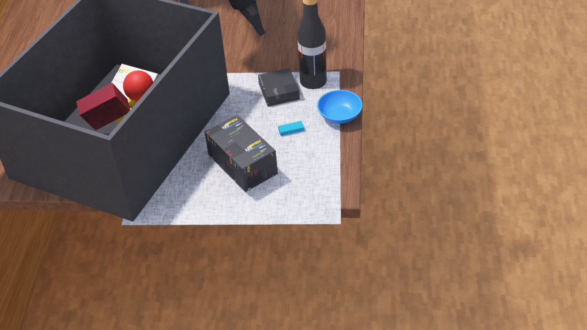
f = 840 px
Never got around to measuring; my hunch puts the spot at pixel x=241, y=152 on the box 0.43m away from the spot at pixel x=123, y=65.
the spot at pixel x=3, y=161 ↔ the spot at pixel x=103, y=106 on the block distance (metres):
0.23
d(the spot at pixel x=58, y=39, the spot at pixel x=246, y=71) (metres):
0.42
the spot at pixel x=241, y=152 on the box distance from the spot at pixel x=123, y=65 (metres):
0.39
